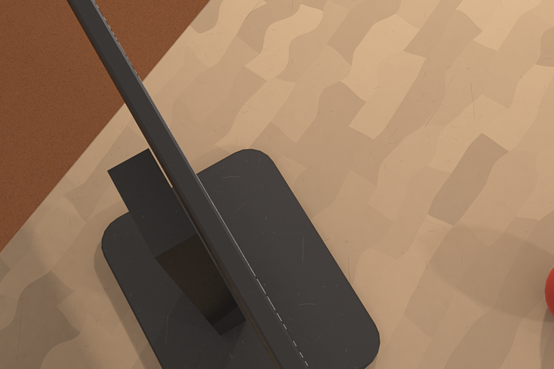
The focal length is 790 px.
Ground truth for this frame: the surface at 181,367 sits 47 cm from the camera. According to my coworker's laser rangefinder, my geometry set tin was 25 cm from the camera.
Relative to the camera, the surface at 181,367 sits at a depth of 47 cm.
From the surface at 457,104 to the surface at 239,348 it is 21 cm.
